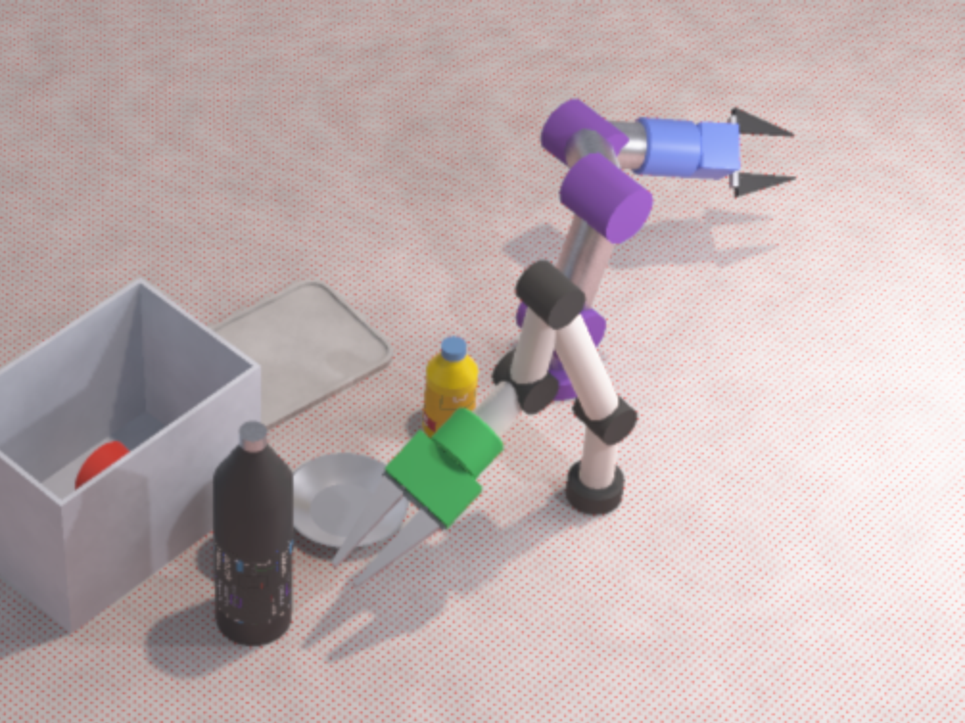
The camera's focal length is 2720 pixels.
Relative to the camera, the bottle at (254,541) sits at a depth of 2.94 meters.
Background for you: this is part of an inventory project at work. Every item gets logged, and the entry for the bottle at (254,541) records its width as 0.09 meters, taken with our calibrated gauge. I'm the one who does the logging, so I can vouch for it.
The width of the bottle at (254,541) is 0.09 meters.
